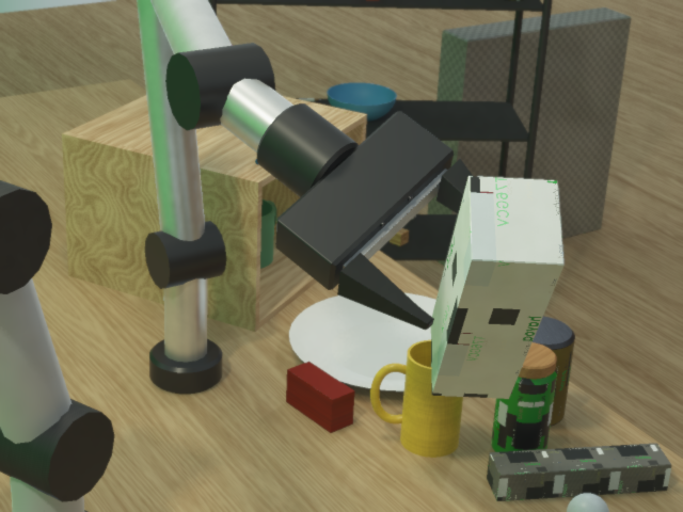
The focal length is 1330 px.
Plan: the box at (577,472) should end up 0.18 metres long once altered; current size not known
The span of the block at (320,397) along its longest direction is 0.09 metres.
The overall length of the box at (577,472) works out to 0.19 metres.
